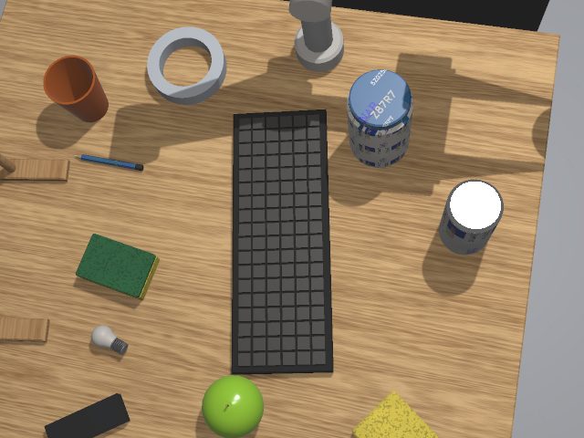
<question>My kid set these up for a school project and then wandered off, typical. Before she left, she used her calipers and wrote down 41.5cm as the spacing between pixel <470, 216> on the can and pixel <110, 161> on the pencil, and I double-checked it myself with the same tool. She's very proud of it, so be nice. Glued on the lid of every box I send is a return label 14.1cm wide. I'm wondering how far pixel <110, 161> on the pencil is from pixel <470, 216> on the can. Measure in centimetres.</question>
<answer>41.5cm.</answer>
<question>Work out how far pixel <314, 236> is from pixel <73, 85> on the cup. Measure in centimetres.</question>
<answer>Approximately 33.6cm.</answer>
